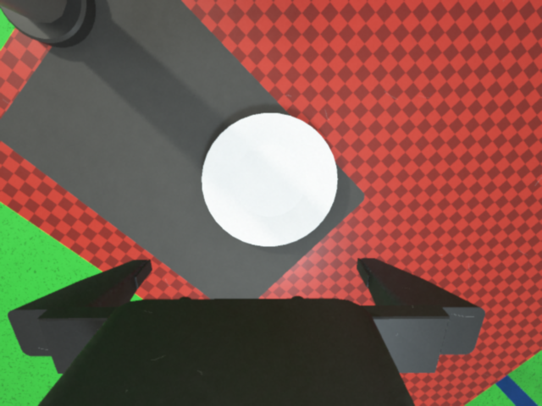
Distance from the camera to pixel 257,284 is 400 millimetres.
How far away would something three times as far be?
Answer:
1200 millimetres
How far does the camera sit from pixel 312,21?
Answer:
308 millimetres
